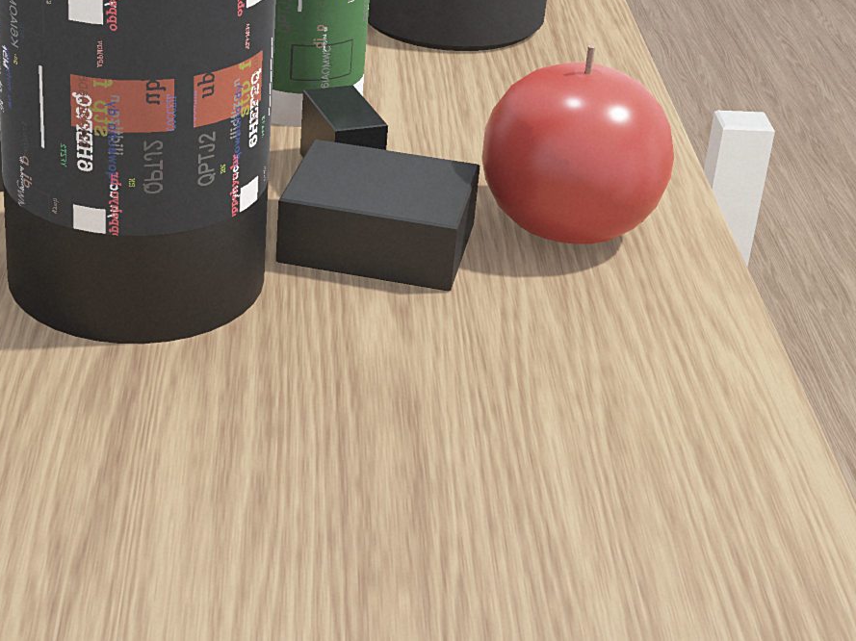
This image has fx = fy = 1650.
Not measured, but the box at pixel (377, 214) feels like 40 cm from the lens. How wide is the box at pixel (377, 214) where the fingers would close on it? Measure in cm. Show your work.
Distance ≈ 56.9 cm
Edge pixels: (280, 197), (471, 229)
Size in pixels = √((471 - 280)² + (229 - 197)²) = 194 px
True size = distance × size in pixels / focal length = 56.9 × 194 / 1650 = 6.7 cm
